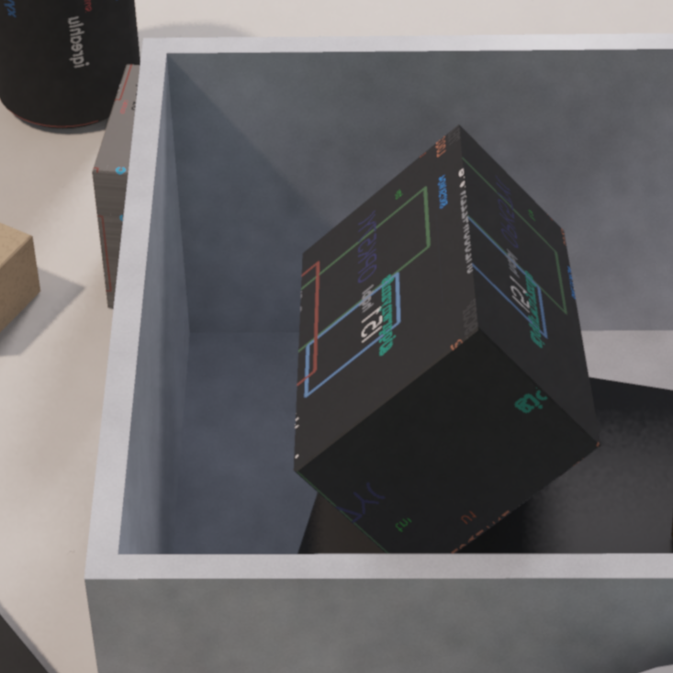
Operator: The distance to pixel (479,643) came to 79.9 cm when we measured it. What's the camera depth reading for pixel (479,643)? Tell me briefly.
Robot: No need to estimate: it's 79.9 cm.
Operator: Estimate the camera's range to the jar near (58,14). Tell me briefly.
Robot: The depth is 115.6 cm.
